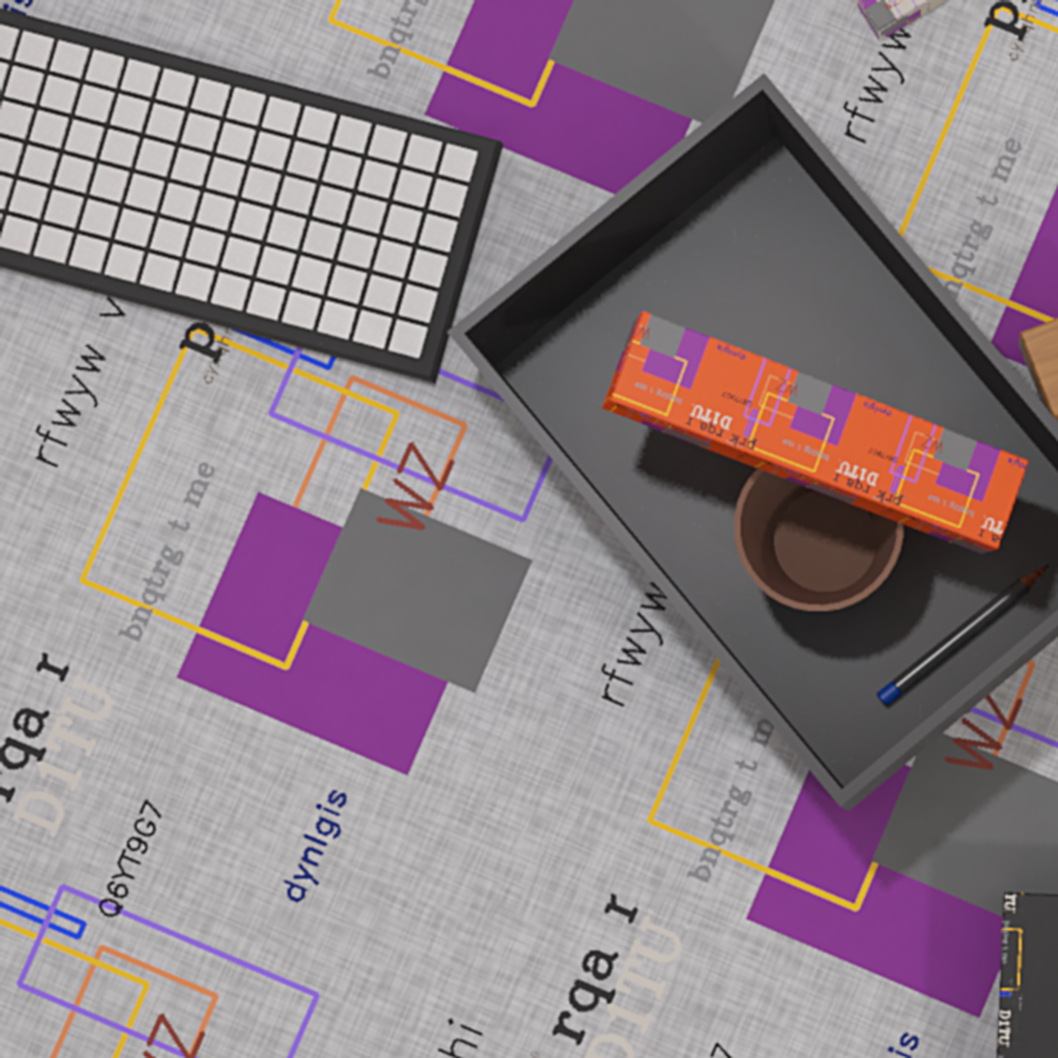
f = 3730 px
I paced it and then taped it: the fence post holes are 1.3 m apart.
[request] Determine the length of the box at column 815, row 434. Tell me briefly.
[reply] The overall length of the box at column 815, row 434 works out to 0.2 m.
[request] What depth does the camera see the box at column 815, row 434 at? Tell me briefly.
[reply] Along the camera's viewing axis, the box at column 815, row 434 is 1.79 m out.
